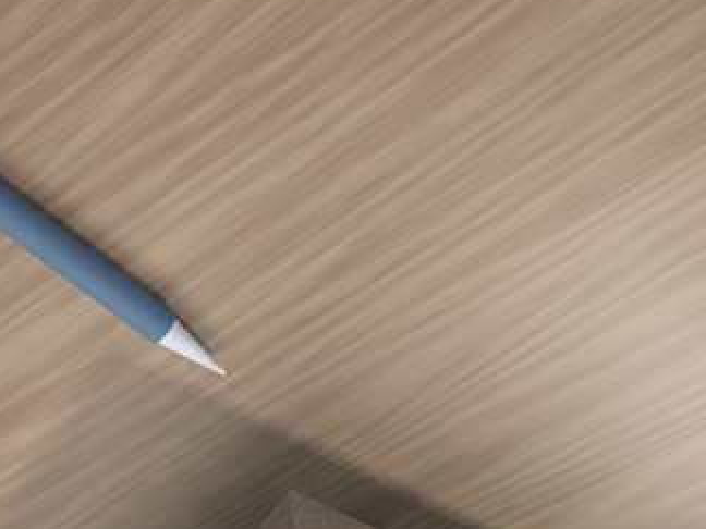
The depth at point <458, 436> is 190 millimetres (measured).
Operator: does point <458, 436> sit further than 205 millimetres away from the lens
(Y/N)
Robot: N
